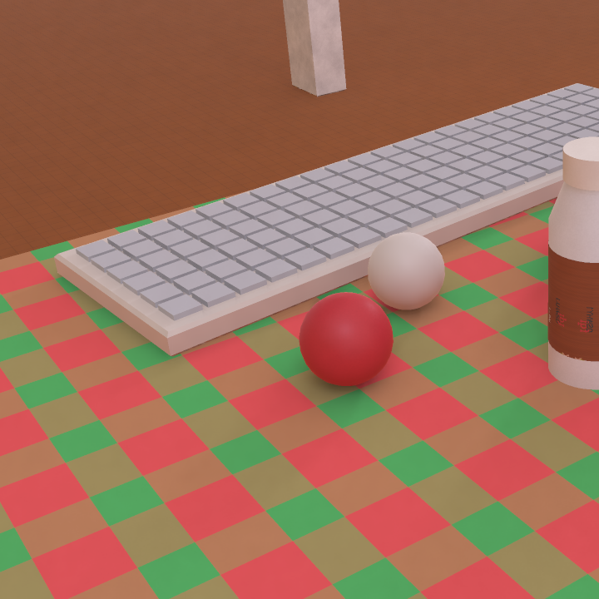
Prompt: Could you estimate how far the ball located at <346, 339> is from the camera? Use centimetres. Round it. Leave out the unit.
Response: 47

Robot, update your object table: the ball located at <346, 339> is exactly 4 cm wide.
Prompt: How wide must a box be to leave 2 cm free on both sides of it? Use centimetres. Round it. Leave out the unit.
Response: 8

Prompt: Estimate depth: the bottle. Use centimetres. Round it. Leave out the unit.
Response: 44

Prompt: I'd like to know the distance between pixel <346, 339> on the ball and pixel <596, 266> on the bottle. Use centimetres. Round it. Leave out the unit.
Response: 11

